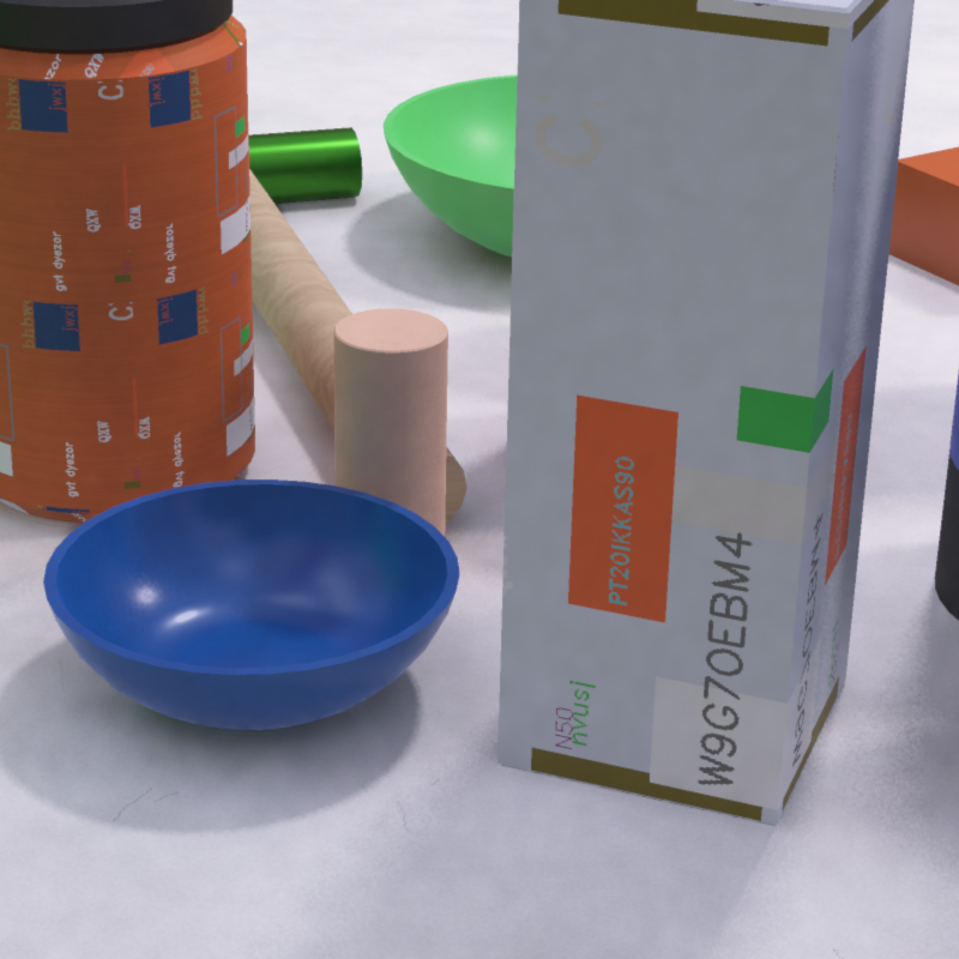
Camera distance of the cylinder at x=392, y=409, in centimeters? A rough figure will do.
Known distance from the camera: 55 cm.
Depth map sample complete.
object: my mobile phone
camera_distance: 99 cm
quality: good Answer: 55 cm
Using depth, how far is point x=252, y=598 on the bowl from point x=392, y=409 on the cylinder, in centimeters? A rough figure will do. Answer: 5 cm
